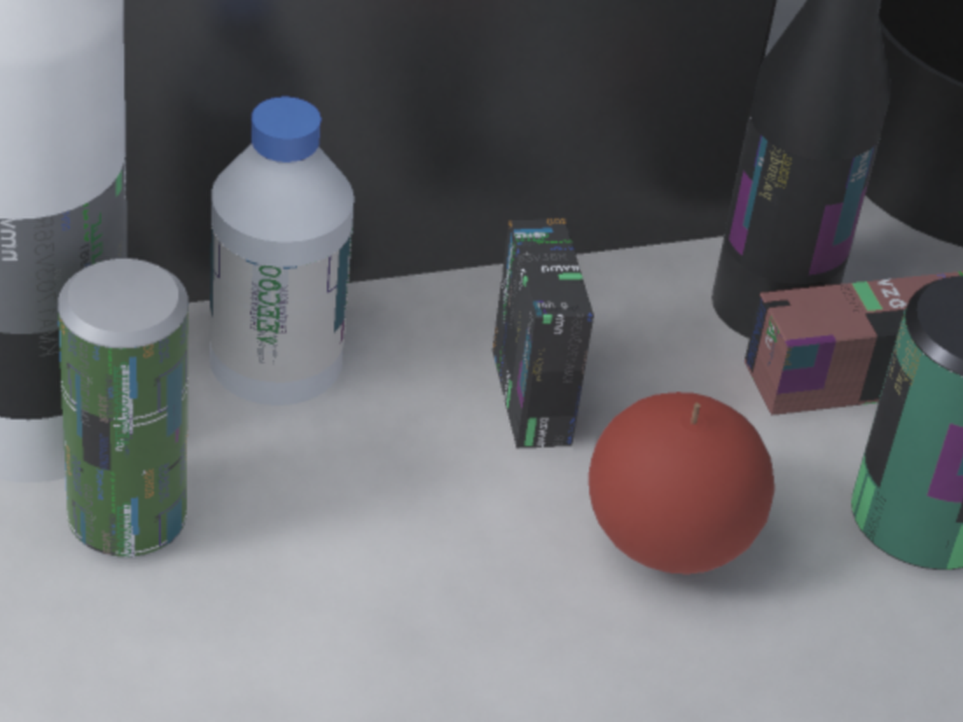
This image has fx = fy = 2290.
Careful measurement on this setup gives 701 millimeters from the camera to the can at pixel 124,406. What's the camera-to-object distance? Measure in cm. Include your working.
Depth ≈ 70.1 cm (given)
No estimate is needed, so the answer is 70.1 cm.
